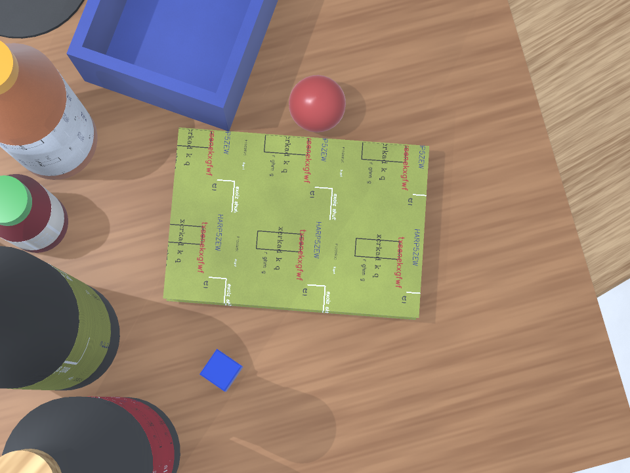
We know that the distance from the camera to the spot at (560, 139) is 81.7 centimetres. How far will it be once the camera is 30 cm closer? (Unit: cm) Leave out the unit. 51.7
